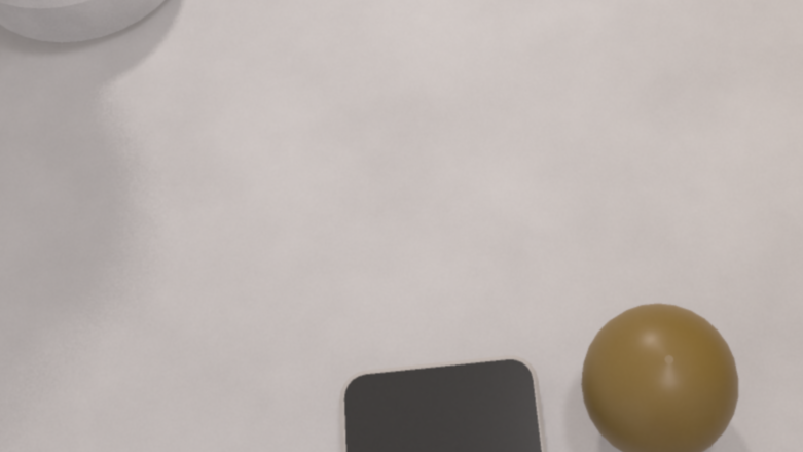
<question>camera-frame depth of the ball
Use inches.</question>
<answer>14.9 in.</answer>
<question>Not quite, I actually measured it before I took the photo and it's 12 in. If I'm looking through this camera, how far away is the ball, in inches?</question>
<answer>It's 12 in, as stated.</answer>
